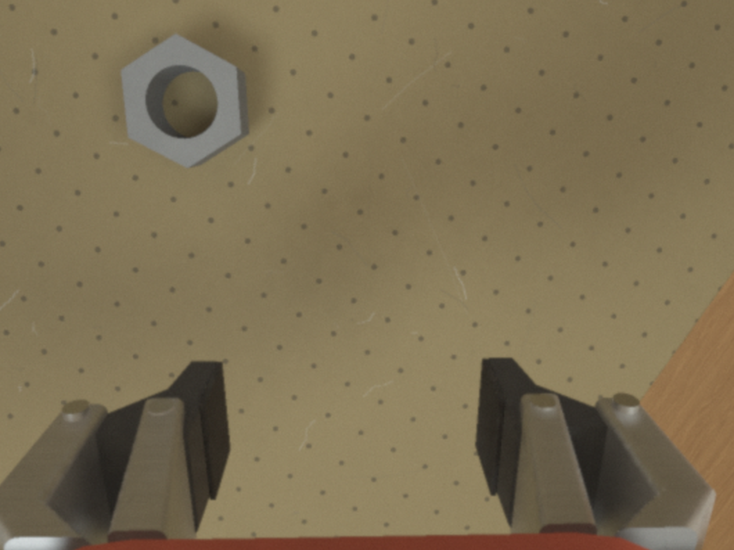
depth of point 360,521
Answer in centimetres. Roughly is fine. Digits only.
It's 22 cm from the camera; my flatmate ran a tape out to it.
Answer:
22
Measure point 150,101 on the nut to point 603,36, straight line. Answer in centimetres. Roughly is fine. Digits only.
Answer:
14
